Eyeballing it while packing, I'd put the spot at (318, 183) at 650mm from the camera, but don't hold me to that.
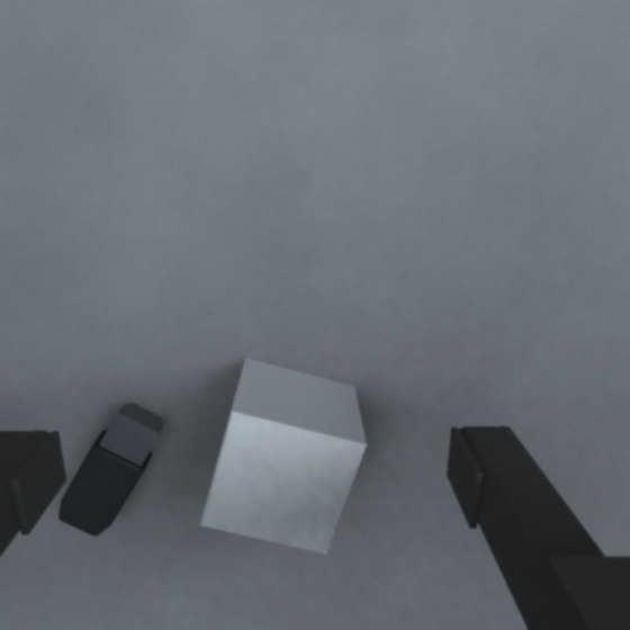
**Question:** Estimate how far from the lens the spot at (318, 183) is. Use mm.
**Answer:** The camera is 136mm from the spot at (318, 183).

